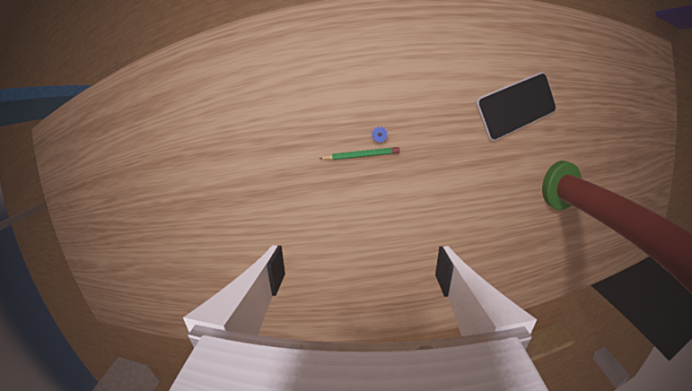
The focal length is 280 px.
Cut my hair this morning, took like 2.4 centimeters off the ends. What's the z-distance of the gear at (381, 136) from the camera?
38.4 centimeters
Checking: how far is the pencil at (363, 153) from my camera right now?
39.5 centimeters
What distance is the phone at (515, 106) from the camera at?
36.2 centimeters
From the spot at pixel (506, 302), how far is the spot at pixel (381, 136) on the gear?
32.9 centimeters
